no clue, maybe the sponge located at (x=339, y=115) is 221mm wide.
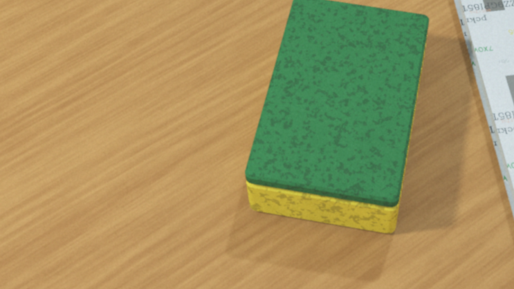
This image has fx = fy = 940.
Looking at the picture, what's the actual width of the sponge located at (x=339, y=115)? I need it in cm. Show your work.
Depth ≈ 36.9 cm
Edges: (265, 100), (412, 125)
Span in the image = √((412 - 265)² + (125 - 100)²) = 149 px
Actual span = depth · span in the image / focal length = 36.9 · 149 / 940 = 5.8 cm
